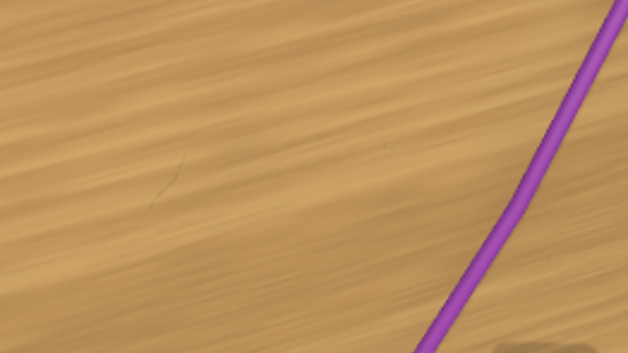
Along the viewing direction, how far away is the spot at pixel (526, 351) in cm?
approx. 30.8 cm
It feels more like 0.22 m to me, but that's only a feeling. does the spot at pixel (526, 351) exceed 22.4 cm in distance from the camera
yes
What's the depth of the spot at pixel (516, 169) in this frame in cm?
approx. 28.9 cm
